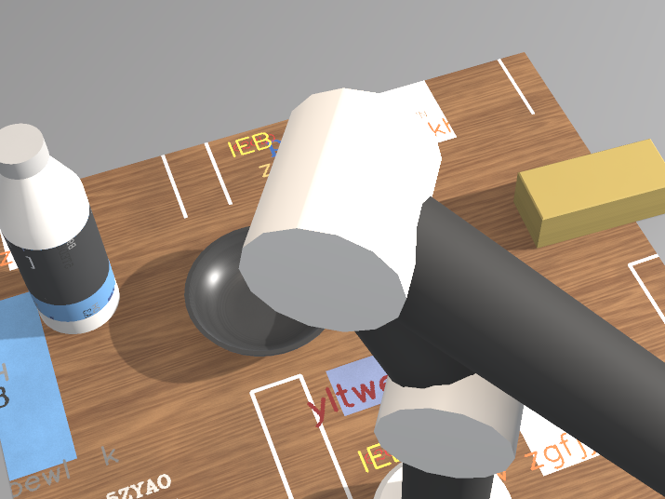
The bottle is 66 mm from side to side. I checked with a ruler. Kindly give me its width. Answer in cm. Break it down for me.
Actual size ~ 6.6 cm (given)
There's nothing to calculate: the width is 6.6 cm.
